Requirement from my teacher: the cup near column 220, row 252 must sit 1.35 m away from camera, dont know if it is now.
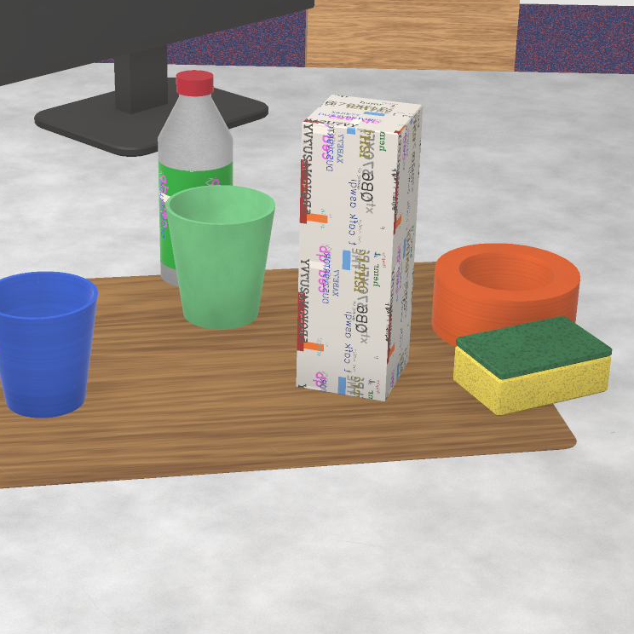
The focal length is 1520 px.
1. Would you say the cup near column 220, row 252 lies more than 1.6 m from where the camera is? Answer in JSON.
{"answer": false}
